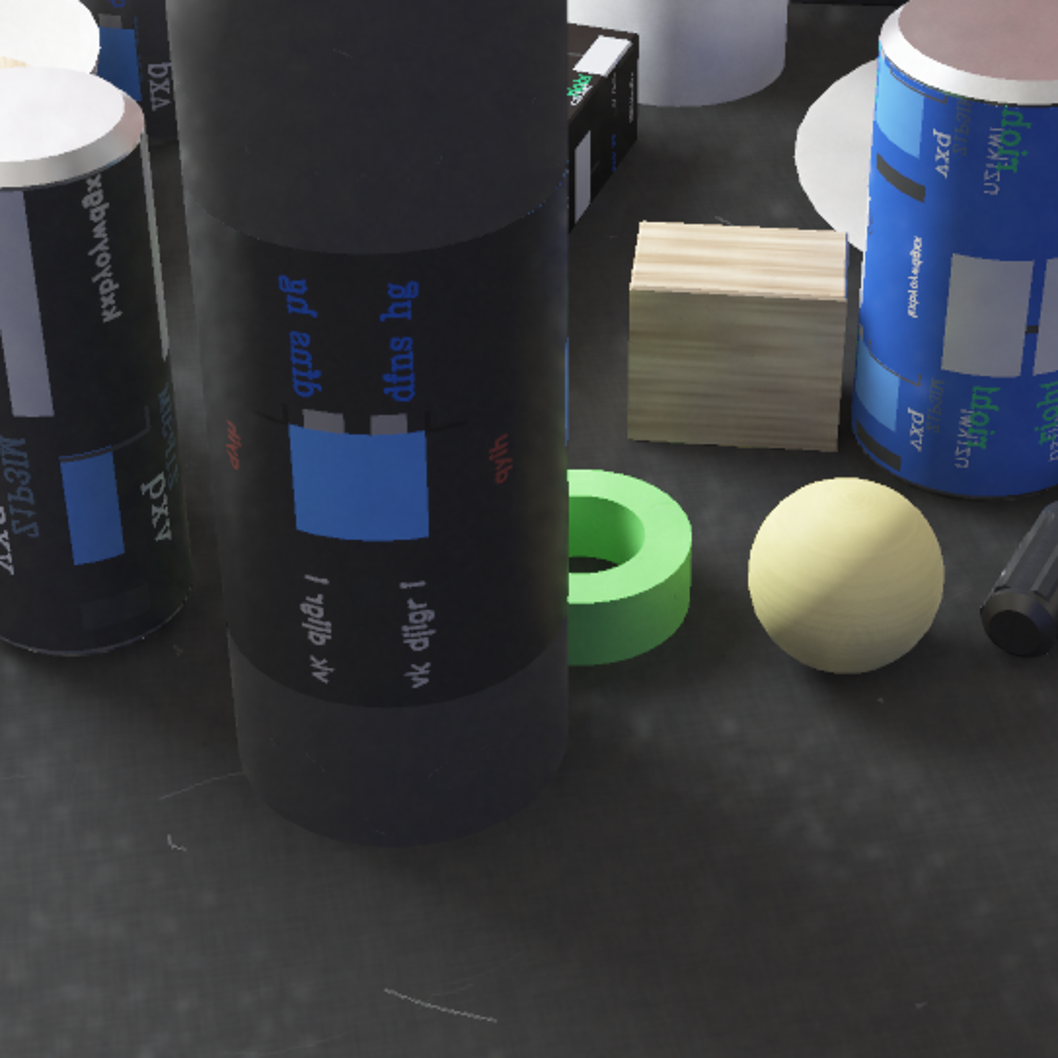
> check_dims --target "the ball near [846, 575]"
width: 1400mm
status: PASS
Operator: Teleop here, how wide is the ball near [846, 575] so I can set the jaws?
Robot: About 44mm, going by the photo. Is 1400mm a typo?
